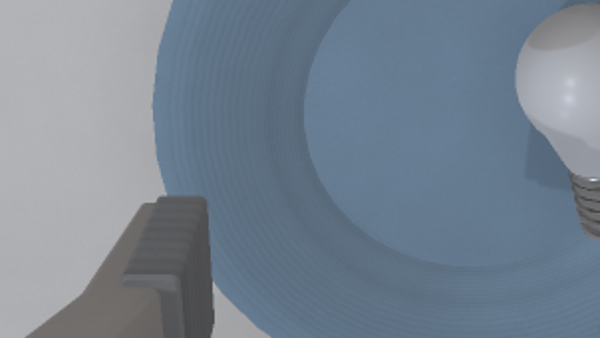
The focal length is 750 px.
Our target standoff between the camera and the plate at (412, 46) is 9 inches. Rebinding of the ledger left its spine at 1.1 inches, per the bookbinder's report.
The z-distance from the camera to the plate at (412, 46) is 6 inches.
